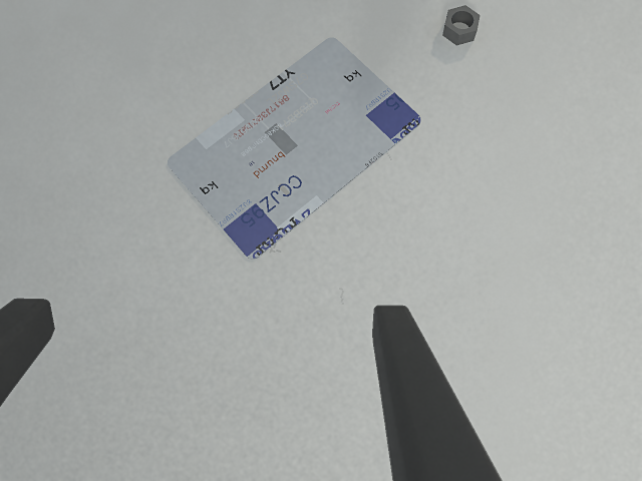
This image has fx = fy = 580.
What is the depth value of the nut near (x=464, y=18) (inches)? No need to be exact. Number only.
9
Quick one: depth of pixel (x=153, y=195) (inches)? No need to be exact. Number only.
9
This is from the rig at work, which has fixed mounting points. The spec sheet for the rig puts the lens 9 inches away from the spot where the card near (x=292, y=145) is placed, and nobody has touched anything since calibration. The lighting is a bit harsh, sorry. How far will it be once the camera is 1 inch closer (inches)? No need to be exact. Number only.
8
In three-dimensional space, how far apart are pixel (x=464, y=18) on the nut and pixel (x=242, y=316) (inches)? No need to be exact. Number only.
6
